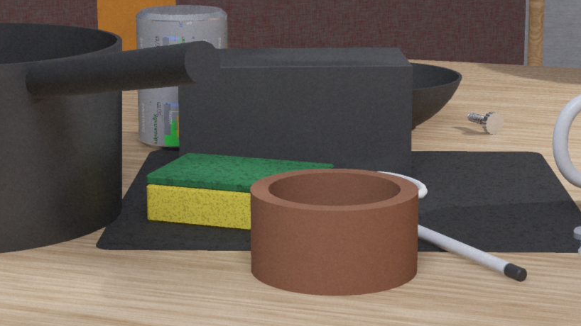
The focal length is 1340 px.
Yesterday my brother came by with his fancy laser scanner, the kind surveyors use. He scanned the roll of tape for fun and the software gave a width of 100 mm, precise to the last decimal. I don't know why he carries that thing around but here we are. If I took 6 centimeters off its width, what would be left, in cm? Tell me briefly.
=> That would be 4 centimeters.
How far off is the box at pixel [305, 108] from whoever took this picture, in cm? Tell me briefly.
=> 104.5 centimeters.
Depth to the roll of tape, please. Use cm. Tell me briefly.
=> The camera is 77.3 centimeters from the roll of tape.
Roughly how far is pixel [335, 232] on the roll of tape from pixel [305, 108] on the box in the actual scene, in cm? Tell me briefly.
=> 28.3 centimeters
